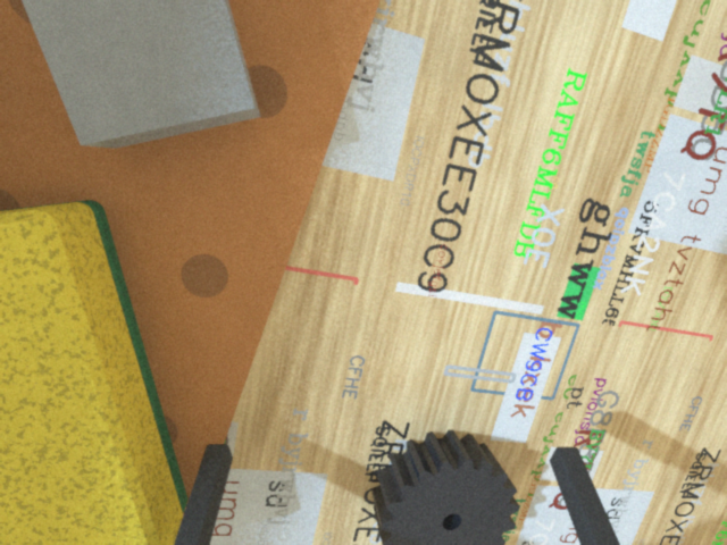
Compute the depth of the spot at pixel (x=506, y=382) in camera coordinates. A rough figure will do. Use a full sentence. The camera depth at the spot at pixel (x=506, y=382) is 15 cm.
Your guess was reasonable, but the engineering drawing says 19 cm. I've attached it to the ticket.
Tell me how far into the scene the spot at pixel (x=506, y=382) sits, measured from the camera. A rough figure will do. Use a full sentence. The spot at pixel (x=506, y=382) has a depth from the camera of 19 cm.
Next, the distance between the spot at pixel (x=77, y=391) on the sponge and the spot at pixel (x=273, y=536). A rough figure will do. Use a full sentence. Taking depth into account, the spot at pixel (x=77, y=391) on the sponge and the spot at pixel (x=273, y=536) are 12 cm apart.
